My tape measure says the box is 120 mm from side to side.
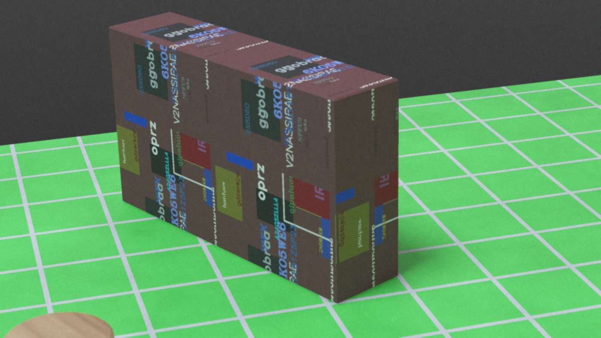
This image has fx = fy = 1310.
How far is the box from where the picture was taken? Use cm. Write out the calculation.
True span = 12.0 cm (as stated)
Endpoints: (224, 249), (284, 45)
Apparent span = √((284 - 224)² + (249 - 45)²) = 213 px
Depth = focal length × true span / apparent span = 1310 × 12.0 / 213 = 73.8 cm
